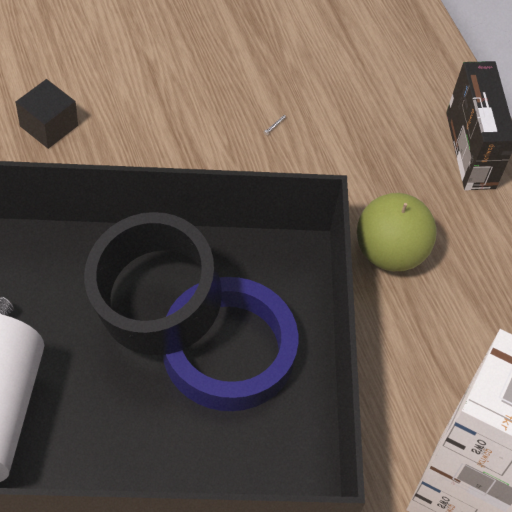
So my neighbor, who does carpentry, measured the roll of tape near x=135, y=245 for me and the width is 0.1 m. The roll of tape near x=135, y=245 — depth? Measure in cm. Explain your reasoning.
Real span = 10.0 cm (as stated)
Edges: (96, 312), (212, 255)
Span in pixels = sqrt((212 - 96)^2 + (312 - 255)^2) = 129 px
Focal length ≈ 1090 px
Distance = focal length * real span / span in pixels = 1090 * 10.0 / 129 = 84.5 cm
